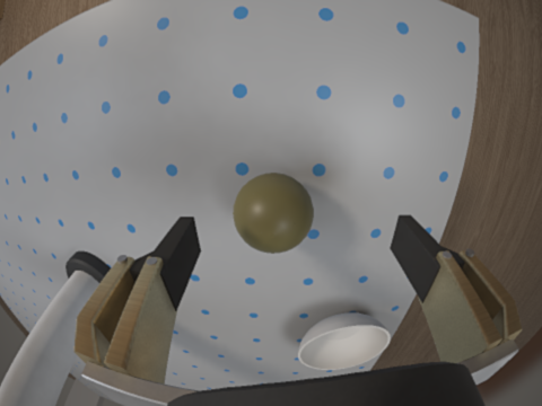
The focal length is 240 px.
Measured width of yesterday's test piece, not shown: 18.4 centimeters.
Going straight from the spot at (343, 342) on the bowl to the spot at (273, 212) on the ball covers 25.3 centimeters.
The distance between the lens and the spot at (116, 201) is 20.4 centimeters.
